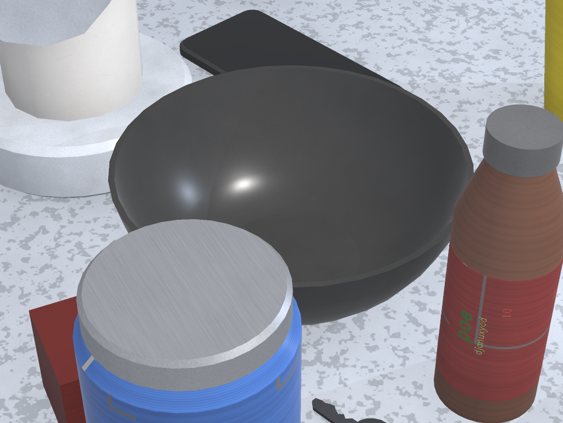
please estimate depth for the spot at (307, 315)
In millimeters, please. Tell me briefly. Close to 517 mm.
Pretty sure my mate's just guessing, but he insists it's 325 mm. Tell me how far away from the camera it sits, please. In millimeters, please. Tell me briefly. It's roughly 517 mm from the lens.
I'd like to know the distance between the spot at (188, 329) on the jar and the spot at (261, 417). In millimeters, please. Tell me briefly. About 43 mm.
